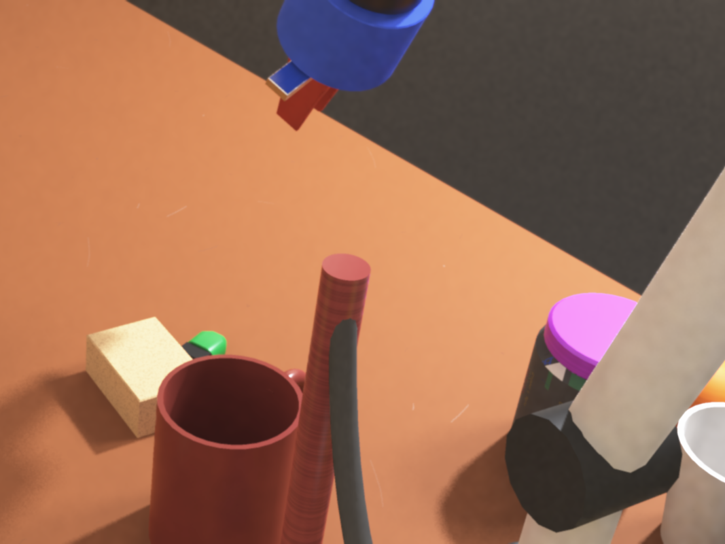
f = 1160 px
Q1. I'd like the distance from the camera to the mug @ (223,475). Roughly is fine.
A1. 22 inches

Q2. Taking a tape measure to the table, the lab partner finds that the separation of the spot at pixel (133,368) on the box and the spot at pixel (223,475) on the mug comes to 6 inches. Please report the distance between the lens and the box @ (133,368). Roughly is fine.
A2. 27 inches

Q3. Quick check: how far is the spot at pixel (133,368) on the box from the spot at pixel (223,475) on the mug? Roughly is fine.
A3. 6 inches

